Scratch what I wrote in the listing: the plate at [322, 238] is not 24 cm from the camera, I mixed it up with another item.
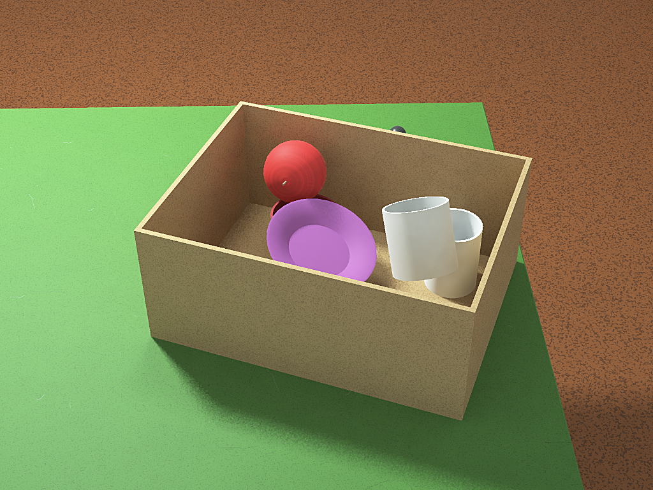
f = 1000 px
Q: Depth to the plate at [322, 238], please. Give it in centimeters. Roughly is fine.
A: Around 128 cm
